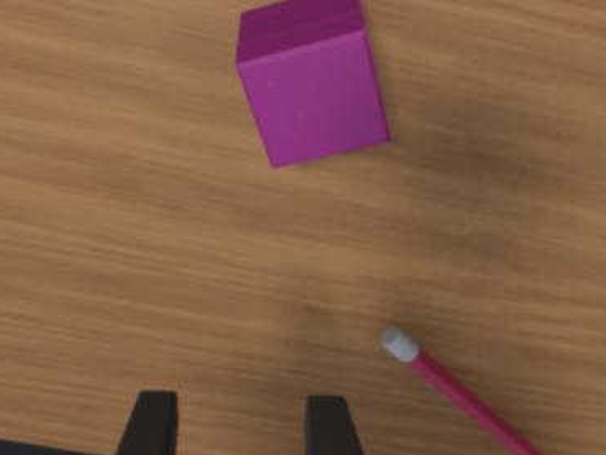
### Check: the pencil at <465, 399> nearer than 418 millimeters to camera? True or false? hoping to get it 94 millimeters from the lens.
true

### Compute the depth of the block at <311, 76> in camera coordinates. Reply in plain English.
I'd say 175 millimeters.

